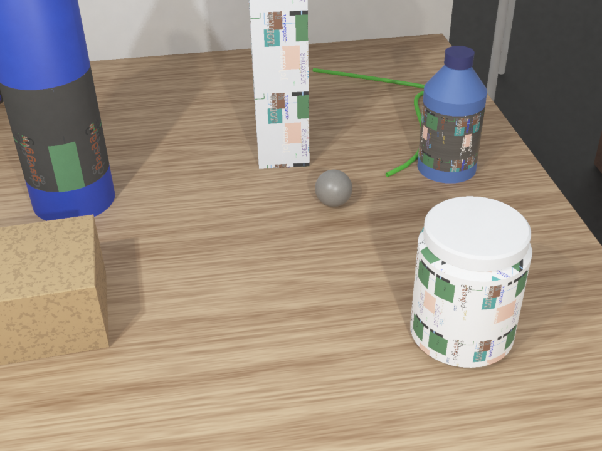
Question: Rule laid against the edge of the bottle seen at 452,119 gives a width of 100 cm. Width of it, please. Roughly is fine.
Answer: 100 cm can't be right. It looks like about 6 cm.

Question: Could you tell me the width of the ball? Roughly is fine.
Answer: roughly 4 cm

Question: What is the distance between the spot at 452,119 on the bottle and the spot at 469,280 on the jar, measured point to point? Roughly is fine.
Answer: I'd say 28 cm.

